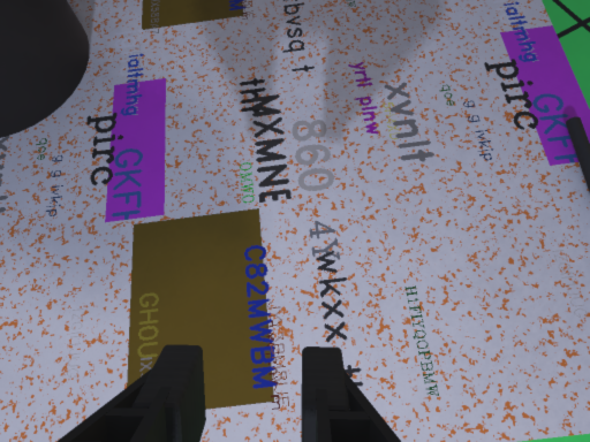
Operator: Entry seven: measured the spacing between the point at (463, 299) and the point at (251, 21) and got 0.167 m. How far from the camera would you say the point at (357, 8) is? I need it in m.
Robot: 0.243 m
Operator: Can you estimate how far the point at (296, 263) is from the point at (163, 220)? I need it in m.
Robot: 0.059 m
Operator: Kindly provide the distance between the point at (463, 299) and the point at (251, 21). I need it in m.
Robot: 0.167 m
